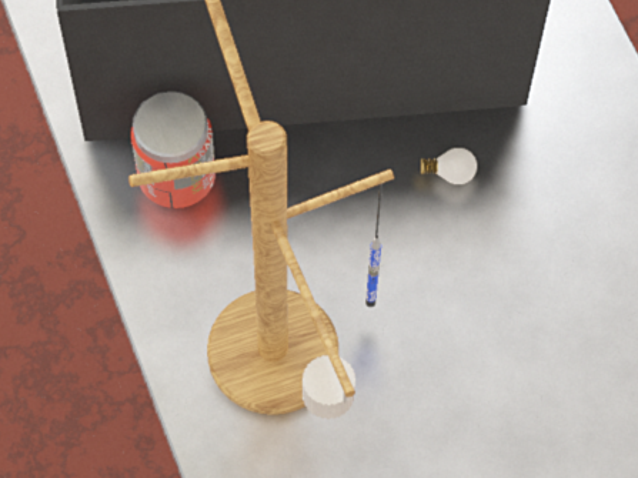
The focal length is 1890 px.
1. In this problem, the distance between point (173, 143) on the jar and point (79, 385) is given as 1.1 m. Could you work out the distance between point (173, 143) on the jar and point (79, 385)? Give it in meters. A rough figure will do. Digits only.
1.1
